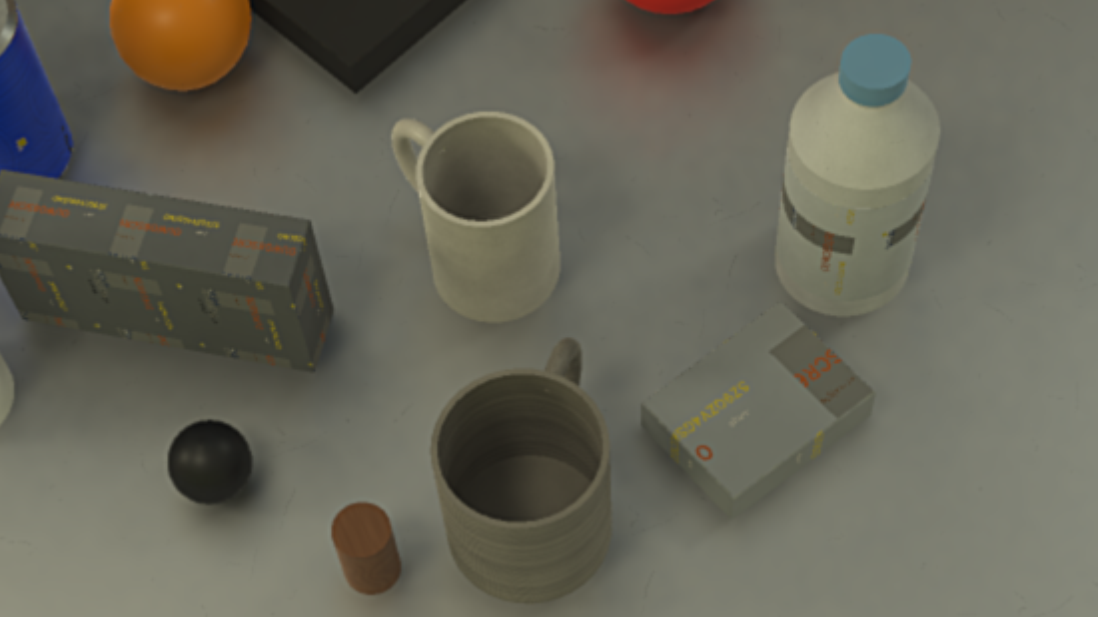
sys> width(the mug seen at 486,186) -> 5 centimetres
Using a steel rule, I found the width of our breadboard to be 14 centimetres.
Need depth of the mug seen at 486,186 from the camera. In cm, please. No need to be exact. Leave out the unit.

82

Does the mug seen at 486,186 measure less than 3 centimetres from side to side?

no

